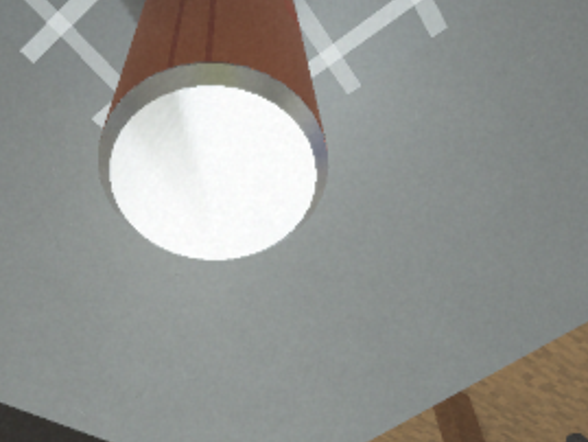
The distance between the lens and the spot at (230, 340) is 39 cm.
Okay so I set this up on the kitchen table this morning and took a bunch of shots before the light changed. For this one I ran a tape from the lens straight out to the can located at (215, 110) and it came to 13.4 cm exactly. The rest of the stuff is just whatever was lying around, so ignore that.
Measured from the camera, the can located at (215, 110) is 13.4 cm away.
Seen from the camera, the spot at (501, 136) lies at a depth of 28.1 cm.
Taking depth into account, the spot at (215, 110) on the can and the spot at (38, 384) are 32.1 cm apart.
